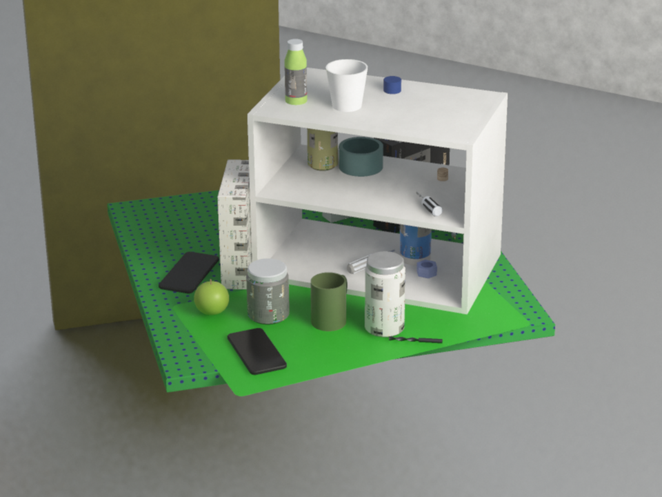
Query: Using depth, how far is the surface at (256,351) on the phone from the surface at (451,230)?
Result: 1.5 ft
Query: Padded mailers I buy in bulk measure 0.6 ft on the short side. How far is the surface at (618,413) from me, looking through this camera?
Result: 14.9 ft
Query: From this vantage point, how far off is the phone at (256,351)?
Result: 10.9 ft
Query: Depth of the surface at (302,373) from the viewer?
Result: 10.7 ft
